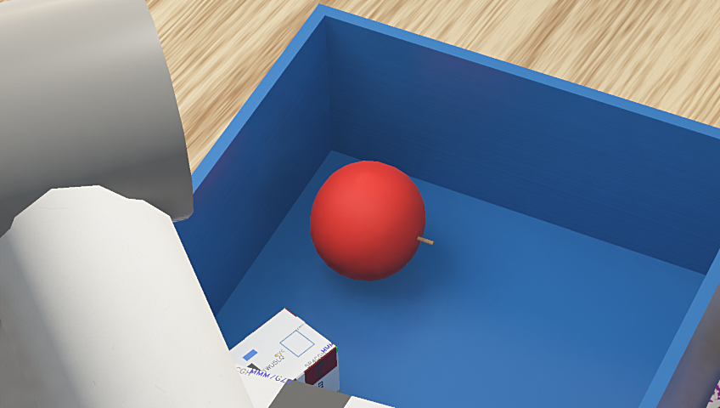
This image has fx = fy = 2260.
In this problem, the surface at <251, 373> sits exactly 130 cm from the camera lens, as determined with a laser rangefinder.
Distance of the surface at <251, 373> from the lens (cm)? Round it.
130 cm
